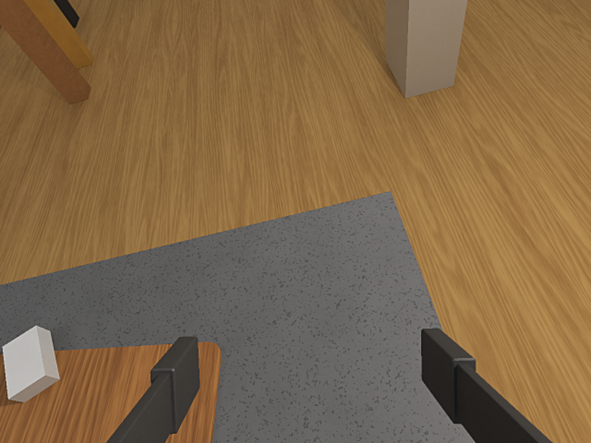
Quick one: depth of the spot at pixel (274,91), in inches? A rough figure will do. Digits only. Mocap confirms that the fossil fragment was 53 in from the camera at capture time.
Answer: 62
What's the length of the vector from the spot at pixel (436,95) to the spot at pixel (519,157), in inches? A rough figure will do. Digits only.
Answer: 15
